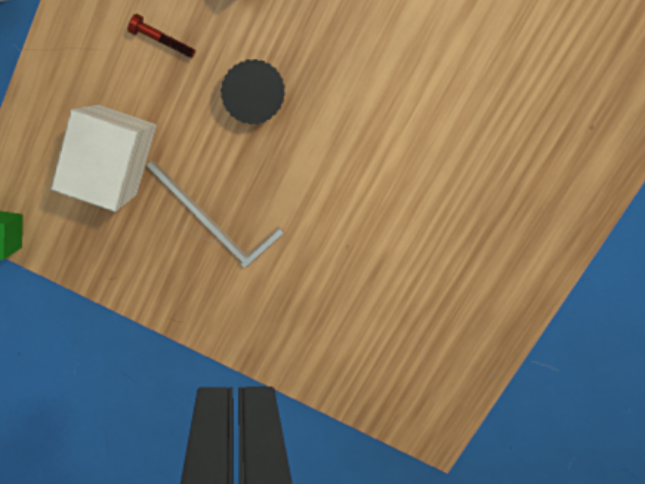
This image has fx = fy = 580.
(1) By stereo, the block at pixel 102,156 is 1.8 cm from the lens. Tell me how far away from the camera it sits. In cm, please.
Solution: 1.8 cm can't be right. It looks like about 28.9 cm.
